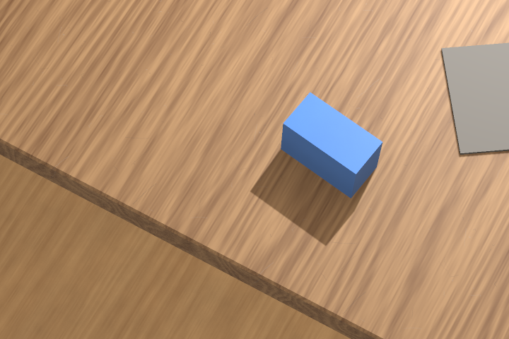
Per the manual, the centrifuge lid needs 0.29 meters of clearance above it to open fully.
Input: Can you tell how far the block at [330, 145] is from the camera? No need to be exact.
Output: About 1.04 meters
